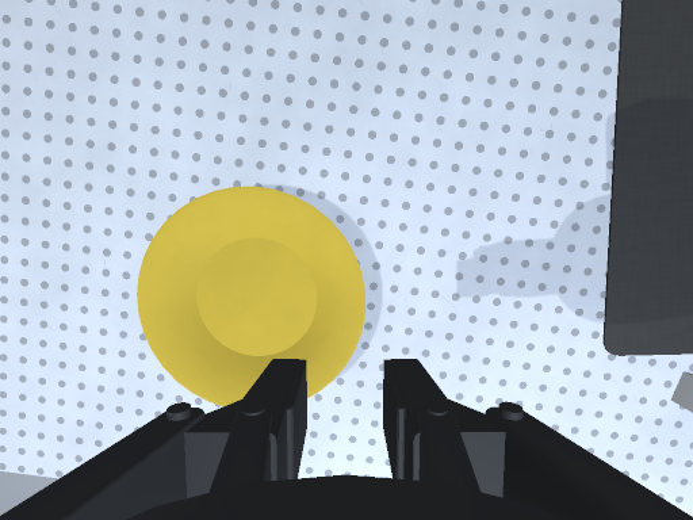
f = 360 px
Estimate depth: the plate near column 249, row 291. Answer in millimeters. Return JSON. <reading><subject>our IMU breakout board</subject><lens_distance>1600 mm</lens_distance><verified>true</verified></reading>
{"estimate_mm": 236}
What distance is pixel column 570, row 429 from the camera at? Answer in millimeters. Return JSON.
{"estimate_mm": 248}
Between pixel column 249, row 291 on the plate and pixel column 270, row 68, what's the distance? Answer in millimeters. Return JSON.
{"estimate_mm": 140}
